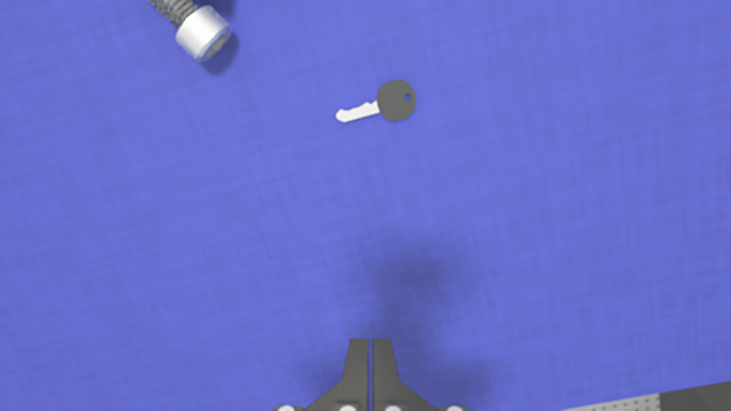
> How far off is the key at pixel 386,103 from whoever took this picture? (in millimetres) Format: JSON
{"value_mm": 243}
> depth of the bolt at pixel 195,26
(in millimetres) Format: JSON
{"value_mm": 212}
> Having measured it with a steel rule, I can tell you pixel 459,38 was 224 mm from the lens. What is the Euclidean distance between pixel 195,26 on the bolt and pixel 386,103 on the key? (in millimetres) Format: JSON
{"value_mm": 99}
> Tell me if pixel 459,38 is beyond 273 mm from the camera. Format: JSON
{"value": false}
